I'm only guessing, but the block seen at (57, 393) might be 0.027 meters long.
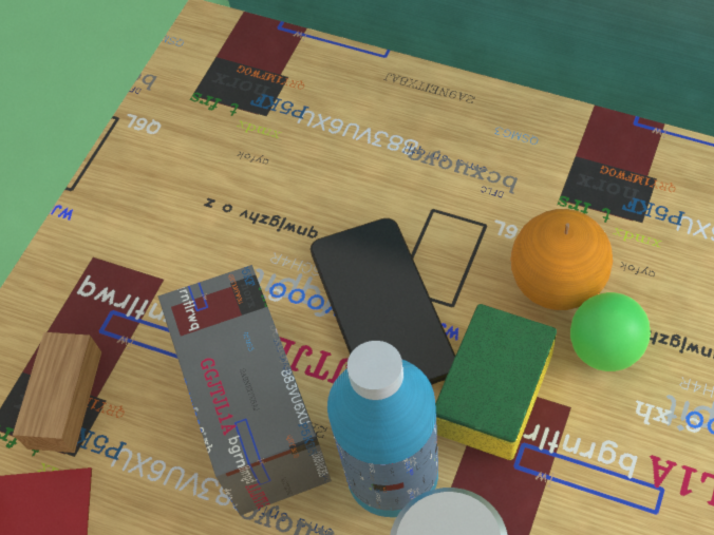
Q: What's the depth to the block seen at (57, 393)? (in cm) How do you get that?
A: Actual size ≈ 8.4 cm
Opposite edges: (41, 450), (72, 335)
Size in the image = sqrt((72 - 41)^2 + (450 - 335)^2) = 119 px
Focal length ≈ 980 px
Distance = focal length * actual size / size in the image = 980 * 8.4 / 119 = 69.2 cm
